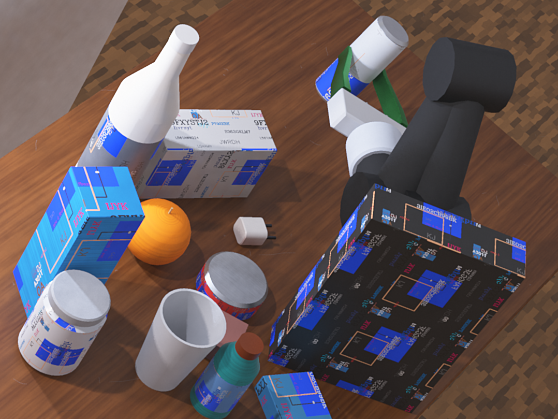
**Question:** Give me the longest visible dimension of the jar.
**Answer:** approx. 0.13 m

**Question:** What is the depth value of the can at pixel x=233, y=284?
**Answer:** approx. 2.56 m

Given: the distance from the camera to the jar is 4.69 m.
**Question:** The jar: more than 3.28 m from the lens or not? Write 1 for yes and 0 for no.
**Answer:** 1

